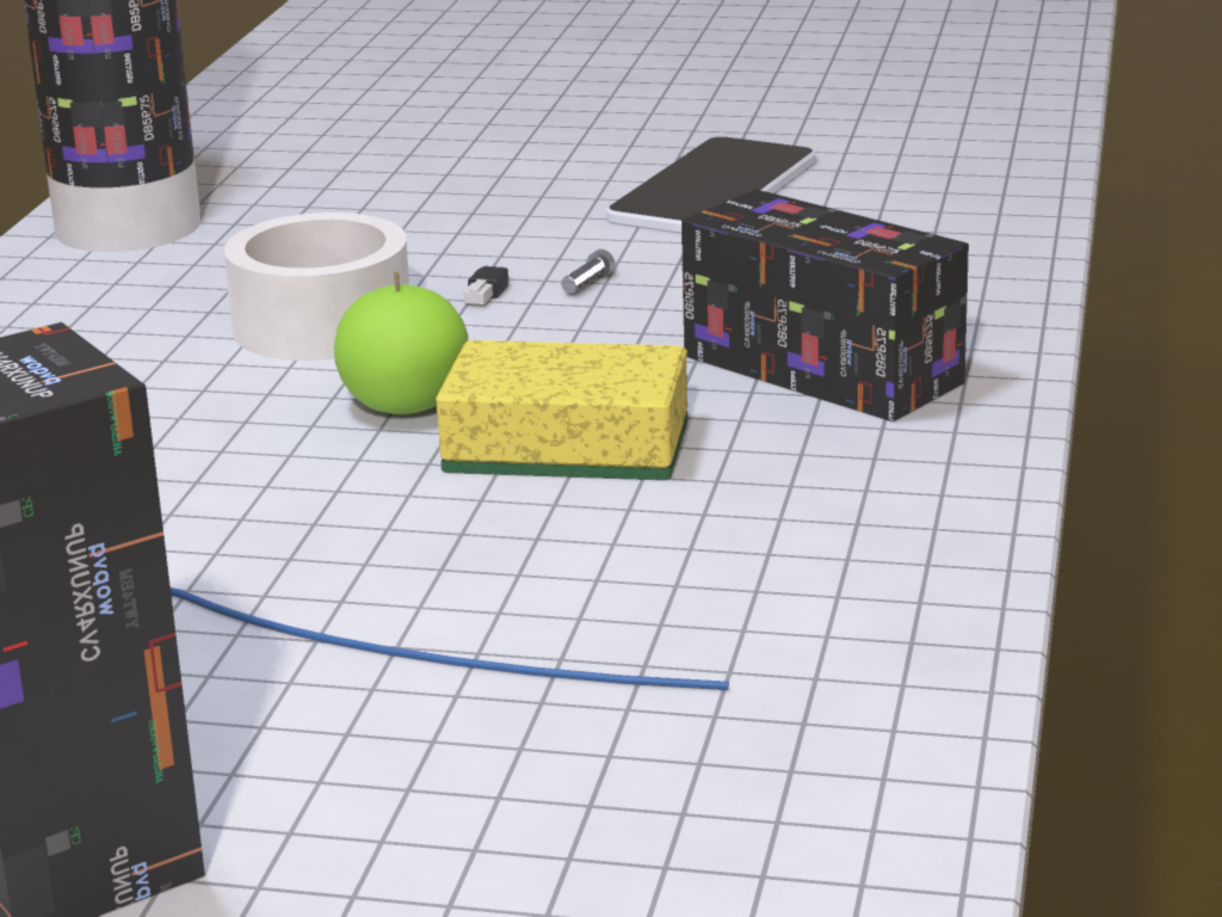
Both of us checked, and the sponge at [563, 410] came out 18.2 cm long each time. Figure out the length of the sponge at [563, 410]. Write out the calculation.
Physical span = 18.2 cm (your figure)
So the length is 18.2 cm.
